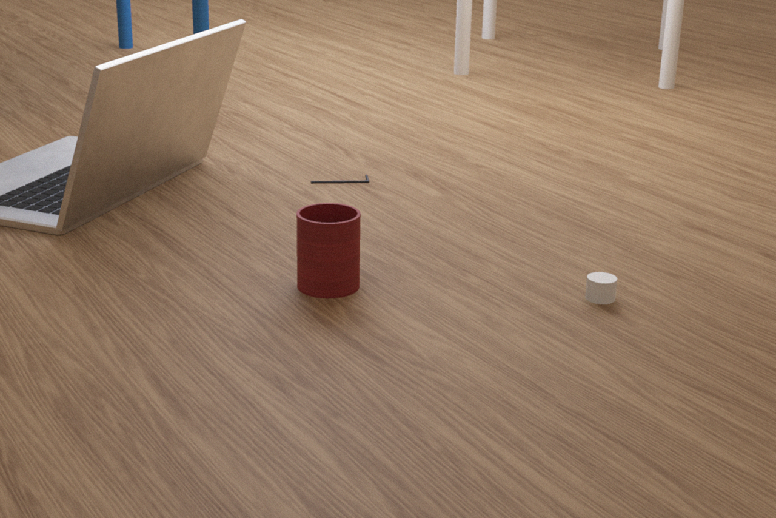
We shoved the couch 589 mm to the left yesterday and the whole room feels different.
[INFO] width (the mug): 63 mm
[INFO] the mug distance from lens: 1145 mm
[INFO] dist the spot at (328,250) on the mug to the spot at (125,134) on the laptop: 343 mm
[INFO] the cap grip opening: 30 mm
